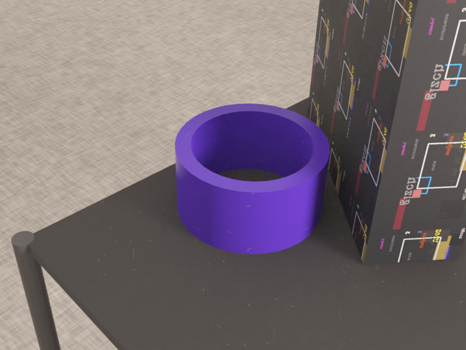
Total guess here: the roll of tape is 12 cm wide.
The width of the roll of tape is 9 cm.
